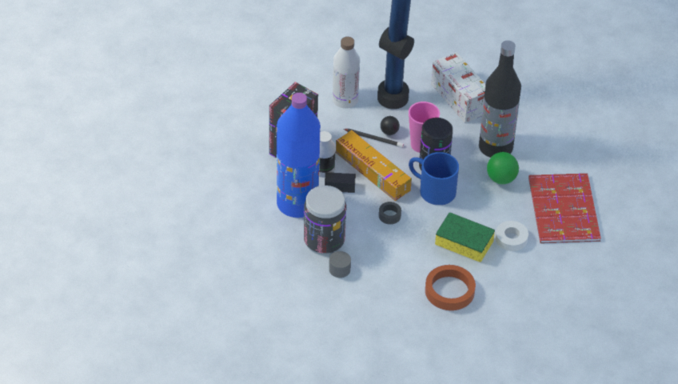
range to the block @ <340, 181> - 4.28 m
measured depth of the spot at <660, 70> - 4.58 m
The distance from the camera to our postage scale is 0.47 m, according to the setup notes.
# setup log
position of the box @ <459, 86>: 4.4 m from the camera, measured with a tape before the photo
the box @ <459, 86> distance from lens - 4.4 m
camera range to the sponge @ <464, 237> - 4.15 m
